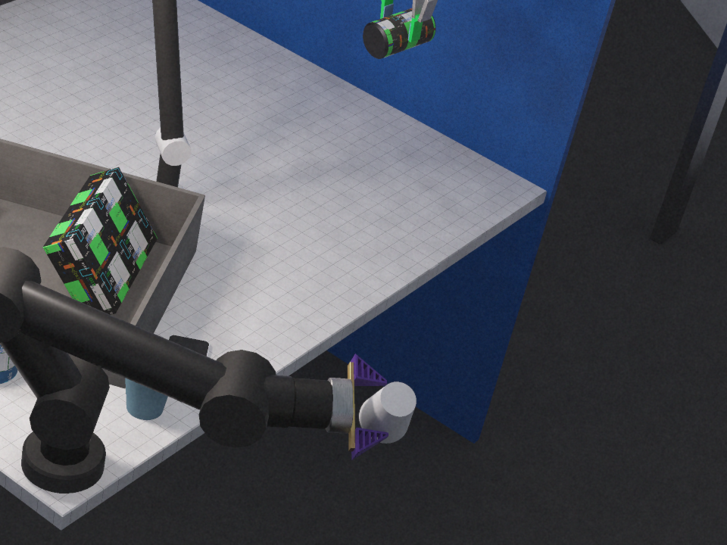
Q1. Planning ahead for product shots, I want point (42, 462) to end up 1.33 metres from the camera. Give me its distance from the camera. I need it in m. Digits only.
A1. 2.36

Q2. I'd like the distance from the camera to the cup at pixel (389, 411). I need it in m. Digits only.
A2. 2.24

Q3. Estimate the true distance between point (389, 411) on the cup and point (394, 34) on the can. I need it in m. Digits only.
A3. 0.88

